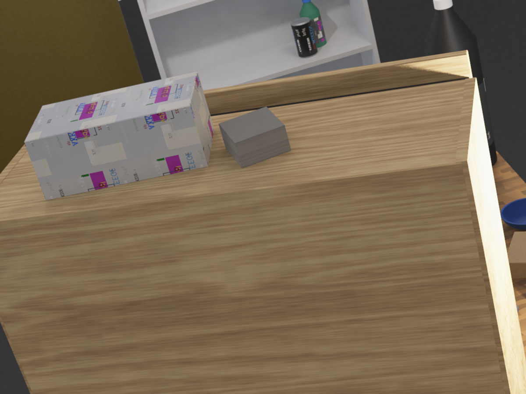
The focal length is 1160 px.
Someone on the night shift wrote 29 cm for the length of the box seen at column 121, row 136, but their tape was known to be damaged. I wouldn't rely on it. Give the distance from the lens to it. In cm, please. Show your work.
True size ≈ 18.7 cm
Edge pixels: (30, 157), (210, 117)
Size in the image = √((210 - 30)² + (157 - 117)²) = 184 px
Depth = focal length × true size / size in the image = 1160 × 18.7 / 184 = 117.9 cm
